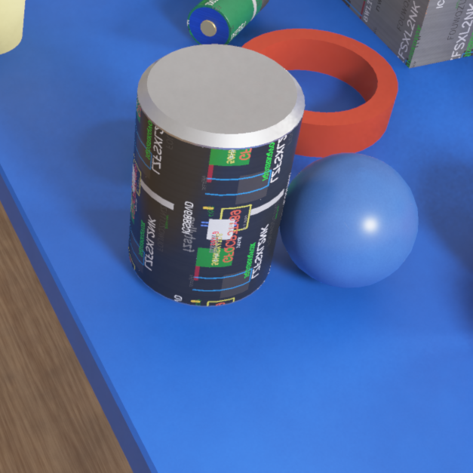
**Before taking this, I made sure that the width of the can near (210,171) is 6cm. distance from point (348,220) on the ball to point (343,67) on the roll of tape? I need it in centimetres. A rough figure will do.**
17cm

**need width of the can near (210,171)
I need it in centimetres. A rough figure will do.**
6cm wide.

